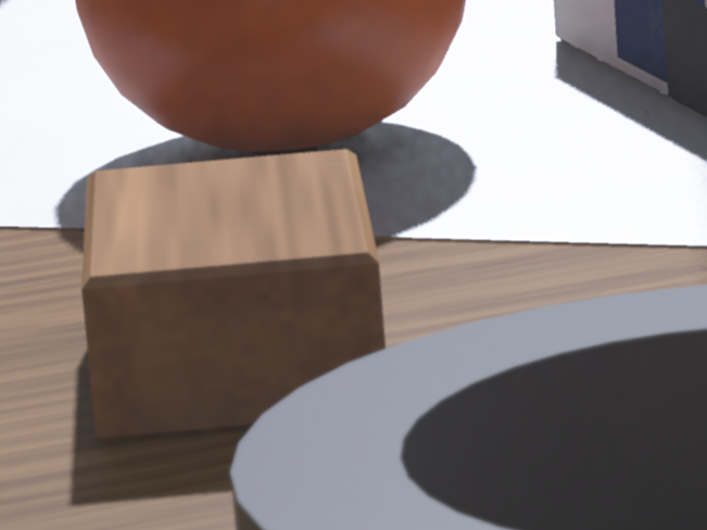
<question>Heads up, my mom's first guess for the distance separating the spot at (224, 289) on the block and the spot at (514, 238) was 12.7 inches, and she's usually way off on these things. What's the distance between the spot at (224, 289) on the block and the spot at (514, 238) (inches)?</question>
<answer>3.7</answer>
